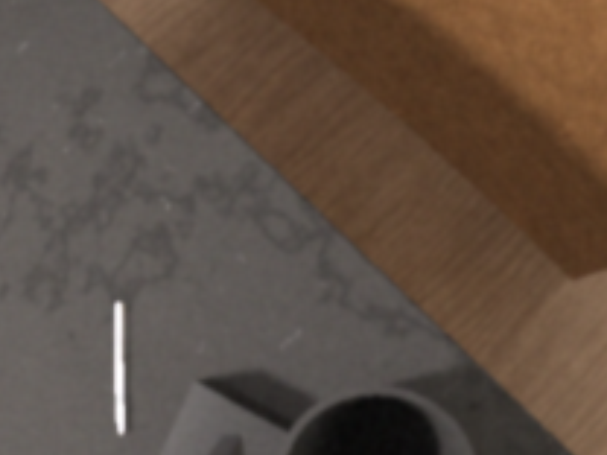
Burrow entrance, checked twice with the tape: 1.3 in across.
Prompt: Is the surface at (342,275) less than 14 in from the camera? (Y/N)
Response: Y

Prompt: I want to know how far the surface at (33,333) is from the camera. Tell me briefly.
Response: Depth: 12.7 in.

